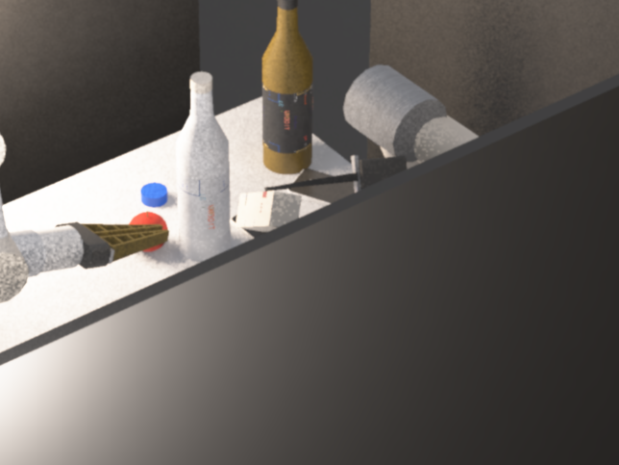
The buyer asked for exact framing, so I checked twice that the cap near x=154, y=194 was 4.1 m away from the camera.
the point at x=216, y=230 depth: 4 m
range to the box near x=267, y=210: 3.6 m
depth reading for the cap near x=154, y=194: 4.1 m
